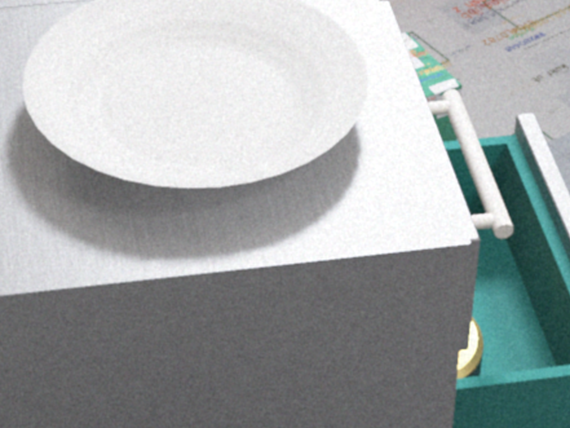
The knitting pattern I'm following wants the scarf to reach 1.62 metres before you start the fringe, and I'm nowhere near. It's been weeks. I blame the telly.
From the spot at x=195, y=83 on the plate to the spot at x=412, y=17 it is 2.27 metres.
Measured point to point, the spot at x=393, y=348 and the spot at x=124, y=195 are 0.17 metres apart.
